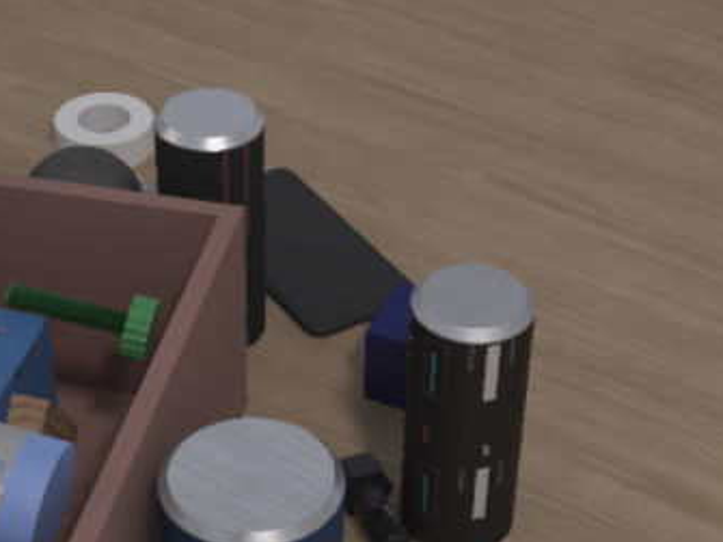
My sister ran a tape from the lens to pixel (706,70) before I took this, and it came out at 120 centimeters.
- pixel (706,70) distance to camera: 120 centimeters.
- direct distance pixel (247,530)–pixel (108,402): 23.6 centimeters.
